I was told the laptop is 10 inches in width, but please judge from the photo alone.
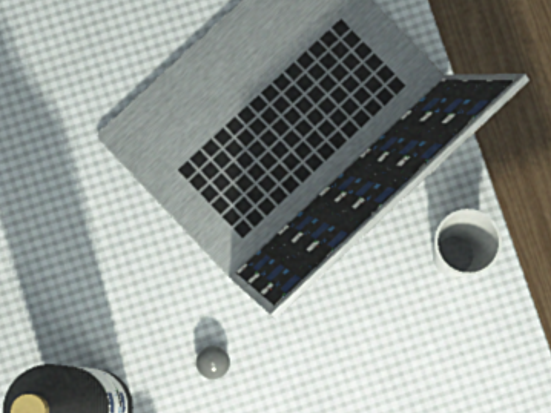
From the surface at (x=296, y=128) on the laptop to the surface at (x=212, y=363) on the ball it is 11.5 inches.
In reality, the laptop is 13.6 inches wide.
